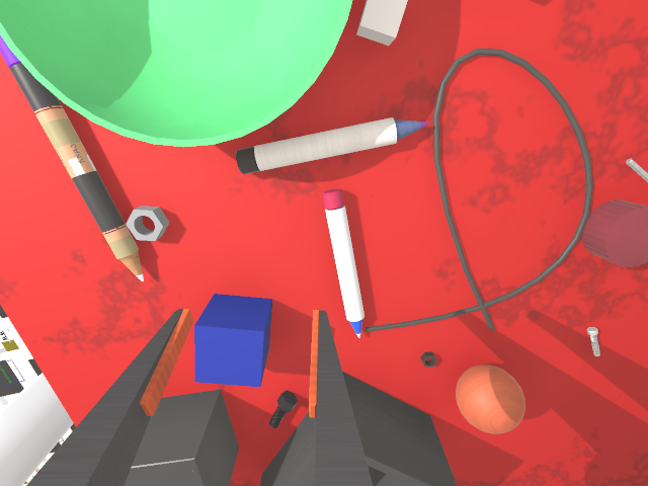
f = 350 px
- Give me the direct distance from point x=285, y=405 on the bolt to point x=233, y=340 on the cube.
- 0.082 m
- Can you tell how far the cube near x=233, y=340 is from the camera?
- 0.204 m
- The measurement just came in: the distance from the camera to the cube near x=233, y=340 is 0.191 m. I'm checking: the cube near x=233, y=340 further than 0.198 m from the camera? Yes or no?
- no
